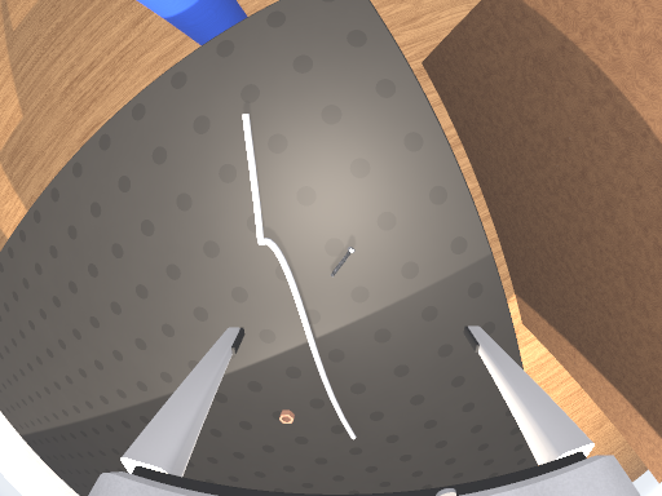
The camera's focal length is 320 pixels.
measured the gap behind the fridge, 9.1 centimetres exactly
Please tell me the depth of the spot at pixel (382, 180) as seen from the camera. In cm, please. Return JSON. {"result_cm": 27.9}
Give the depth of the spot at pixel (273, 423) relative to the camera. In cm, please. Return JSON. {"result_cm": 36.4}
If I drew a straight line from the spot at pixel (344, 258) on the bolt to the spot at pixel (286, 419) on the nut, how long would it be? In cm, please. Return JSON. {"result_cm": 22.1}
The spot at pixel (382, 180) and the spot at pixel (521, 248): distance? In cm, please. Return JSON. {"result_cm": 87.7}
